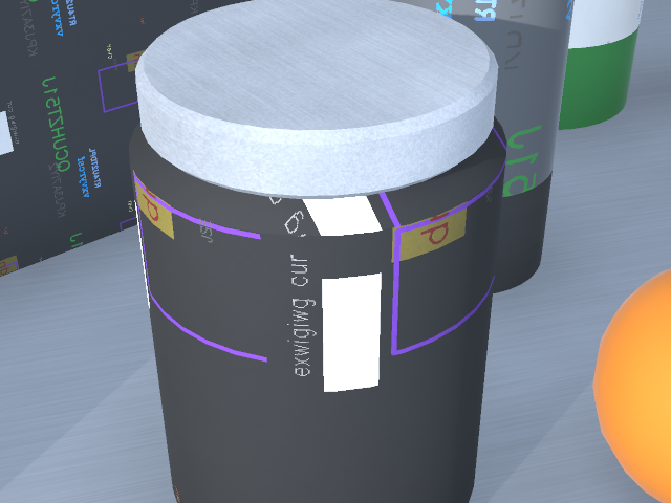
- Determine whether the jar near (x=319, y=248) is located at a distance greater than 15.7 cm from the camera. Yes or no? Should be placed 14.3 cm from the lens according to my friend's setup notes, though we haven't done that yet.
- yes
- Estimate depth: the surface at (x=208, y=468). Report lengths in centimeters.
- about 24.5 cm
